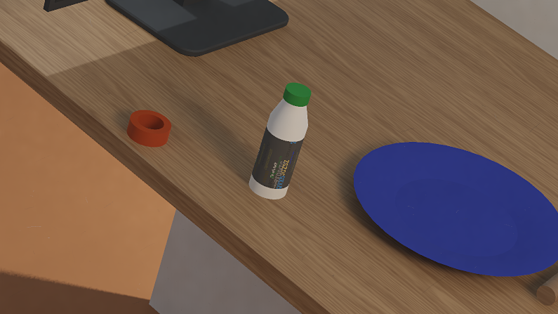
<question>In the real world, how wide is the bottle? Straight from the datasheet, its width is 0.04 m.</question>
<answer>0.04 m.</answer>
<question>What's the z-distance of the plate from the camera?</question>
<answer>2 m.</answer>
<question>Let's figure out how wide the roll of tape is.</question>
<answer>0.04 m.</answer>
